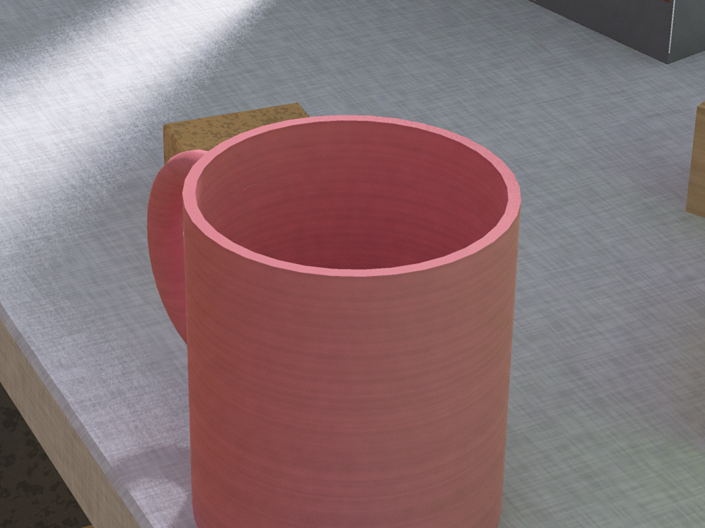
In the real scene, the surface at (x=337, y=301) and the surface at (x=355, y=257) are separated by 8.4 centimeters, point to point.
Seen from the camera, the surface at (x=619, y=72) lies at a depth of 76.6 centimeters.
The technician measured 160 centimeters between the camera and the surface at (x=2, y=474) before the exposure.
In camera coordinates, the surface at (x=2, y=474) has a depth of 160 centimeters.
